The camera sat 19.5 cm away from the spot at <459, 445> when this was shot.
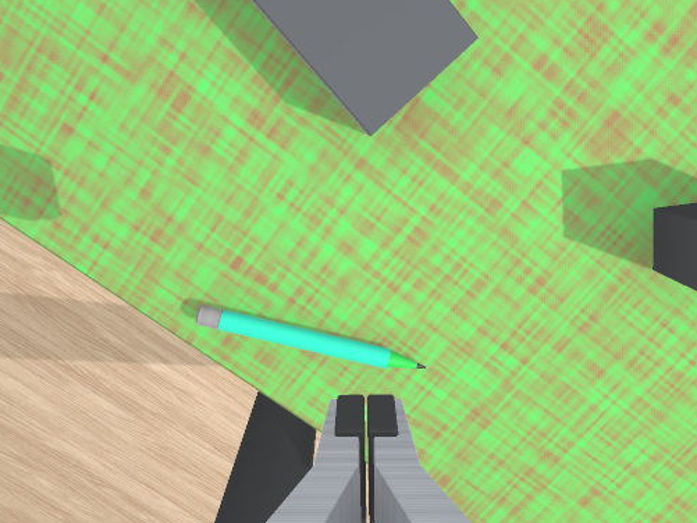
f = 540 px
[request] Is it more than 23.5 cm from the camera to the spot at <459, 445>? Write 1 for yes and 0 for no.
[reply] 0
